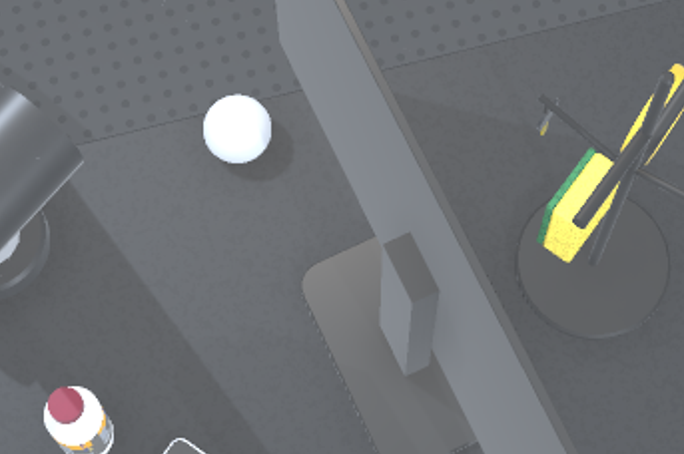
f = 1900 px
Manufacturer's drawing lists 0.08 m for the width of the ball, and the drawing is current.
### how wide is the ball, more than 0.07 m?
Yep.

